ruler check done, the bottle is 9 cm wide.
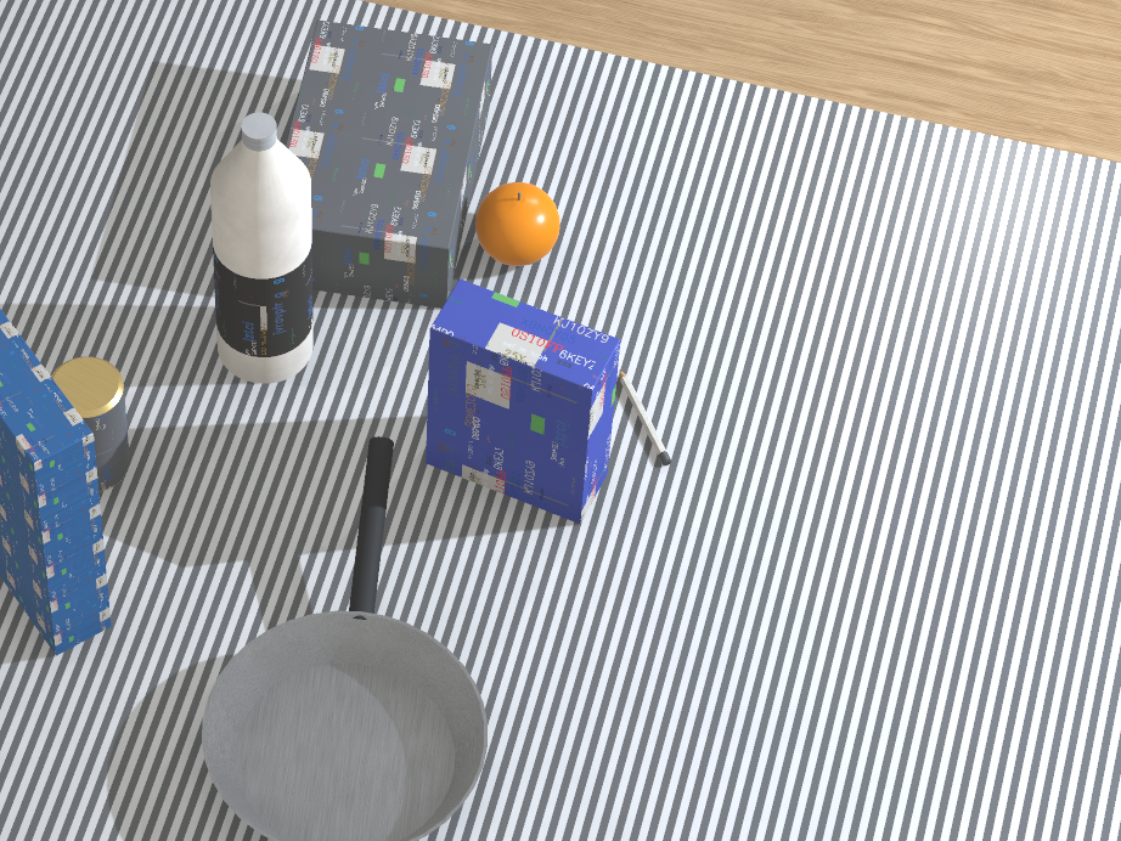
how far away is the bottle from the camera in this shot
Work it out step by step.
True span = 9.0 cm (given)
Edge pixels: (213, 249), (311, 246)
Span in pixels = sqrt((311 - 213)^2 + (249 - 246)^2) = 98 px
Focal length: about 3720 px
Depth = focal length * true span / span in pixels = 3720 * 9.0 / 98 = 341.6 cm
